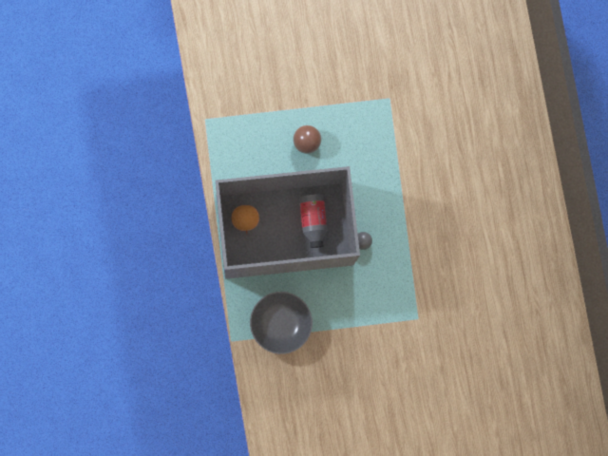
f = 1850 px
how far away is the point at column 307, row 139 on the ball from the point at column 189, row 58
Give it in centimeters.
35cm
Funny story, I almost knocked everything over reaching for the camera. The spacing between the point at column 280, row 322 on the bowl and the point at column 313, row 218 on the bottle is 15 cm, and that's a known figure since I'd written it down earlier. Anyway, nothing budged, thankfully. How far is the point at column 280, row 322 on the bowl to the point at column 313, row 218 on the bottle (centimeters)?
15cm
